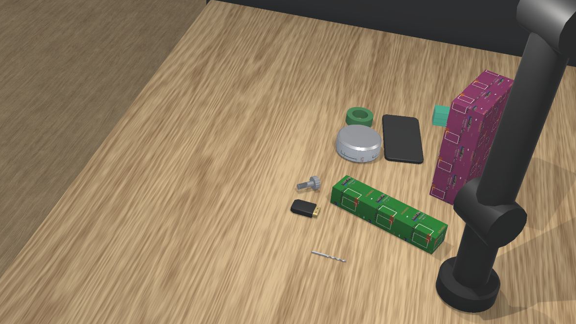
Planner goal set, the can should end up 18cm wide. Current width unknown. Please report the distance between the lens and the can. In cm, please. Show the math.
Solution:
True size: about 8.3 cm
Edge pixels: (336, 139), (380, 147)
Size in pixels = sqrt((380 - 336)^2 + (147 - 139)^2) = 45 px
Focal length: about 790 px
Depth = focal length * true size / size in pixels = 790 * 8.3 / 45 = 145.7 cm
